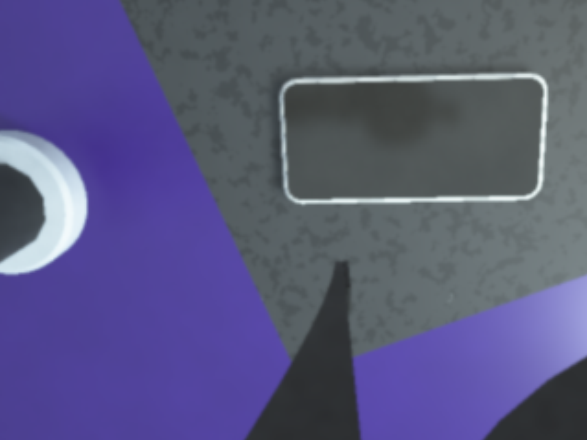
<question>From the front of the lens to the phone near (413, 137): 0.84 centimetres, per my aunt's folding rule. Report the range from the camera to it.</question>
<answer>Roughly 31.7 centimetres. The 0.84 centimetres figure must have the wrong number or unit.</answer>
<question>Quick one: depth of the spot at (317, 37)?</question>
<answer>31.2 centimetres</answer>
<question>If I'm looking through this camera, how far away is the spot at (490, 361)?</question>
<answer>36.8 centimetres</answer>
